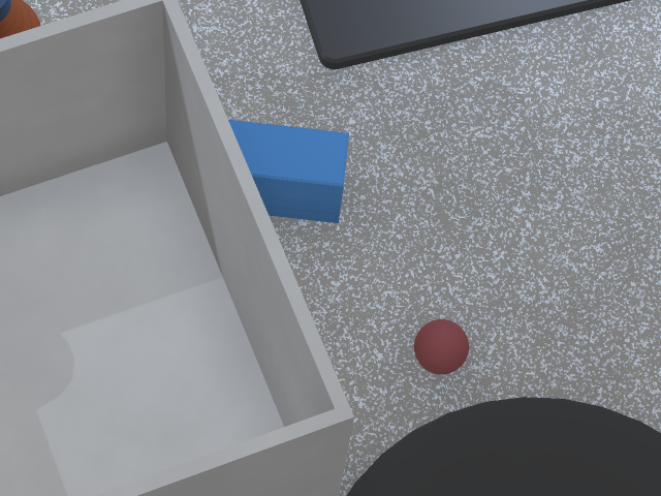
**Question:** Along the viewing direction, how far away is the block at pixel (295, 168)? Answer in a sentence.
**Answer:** Its depth is about 125.5 cm.

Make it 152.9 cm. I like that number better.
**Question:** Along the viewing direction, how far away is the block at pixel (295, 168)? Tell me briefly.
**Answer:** Close to 125.5 cm.

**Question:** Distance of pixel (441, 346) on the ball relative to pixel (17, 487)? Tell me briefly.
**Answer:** Approximately 25.1 cm.

